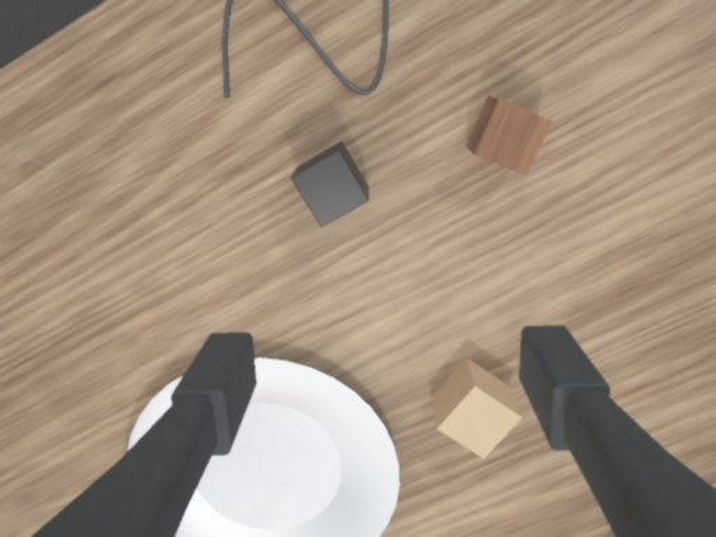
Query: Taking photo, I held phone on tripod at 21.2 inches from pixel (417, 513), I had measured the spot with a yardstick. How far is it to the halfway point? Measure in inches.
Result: 10.6 inches
